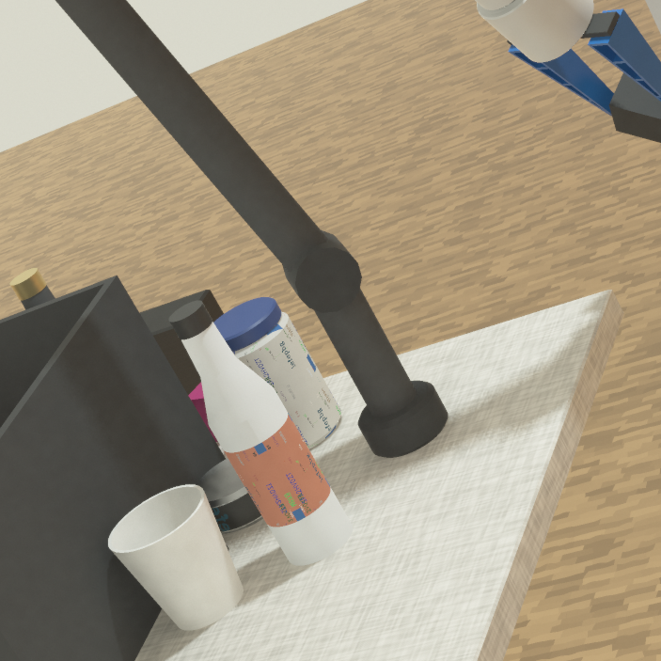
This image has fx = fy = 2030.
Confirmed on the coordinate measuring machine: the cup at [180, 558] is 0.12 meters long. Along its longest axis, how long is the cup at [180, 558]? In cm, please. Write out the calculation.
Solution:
Actual size ≈ 12.0 cm (your figure)
So the length is 12.0 cm.
